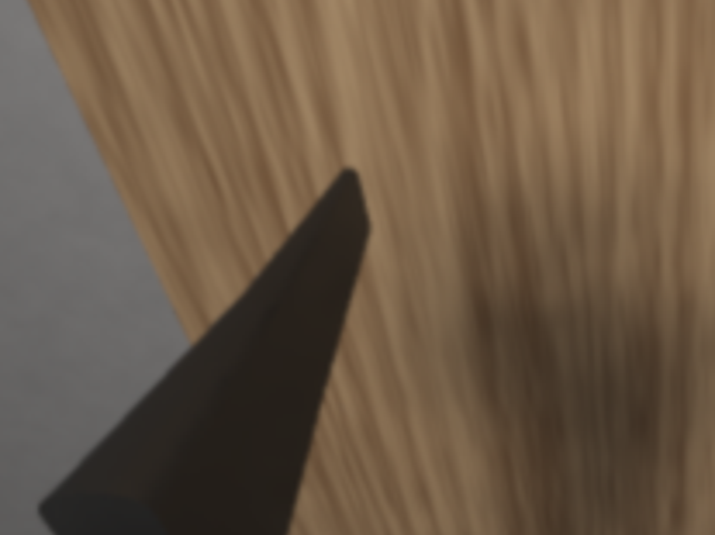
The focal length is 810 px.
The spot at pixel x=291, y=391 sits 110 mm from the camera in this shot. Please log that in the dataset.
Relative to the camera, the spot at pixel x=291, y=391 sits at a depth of 110 mm.
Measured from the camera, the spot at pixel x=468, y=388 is 350 mm away.
